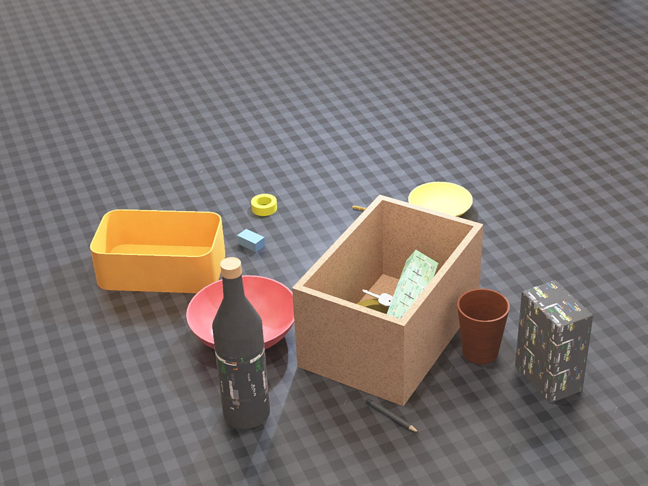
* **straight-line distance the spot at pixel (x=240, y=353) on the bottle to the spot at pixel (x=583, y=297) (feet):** 2.2
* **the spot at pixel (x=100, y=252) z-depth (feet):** 6.8
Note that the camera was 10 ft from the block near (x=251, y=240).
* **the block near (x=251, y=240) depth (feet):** 10
